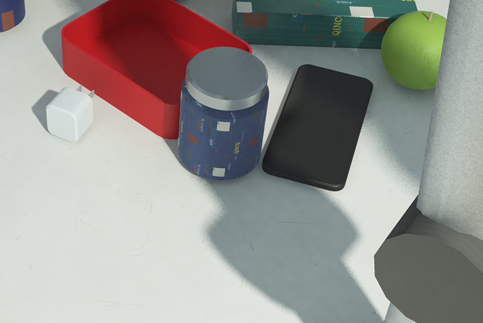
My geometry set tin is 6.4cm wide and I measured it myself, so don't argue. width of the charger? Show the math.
Depth: about 84.1 cm
Edges: (46, 112), (93, 114)
Span in pixels = sqrt((93 - 46)^2 + (114 - 112)^2) = 47 px
Focal length: about 970 px
Real span = depth * span in pixels / focal length = 84.1 * 47 / 970 = 4.1 cm
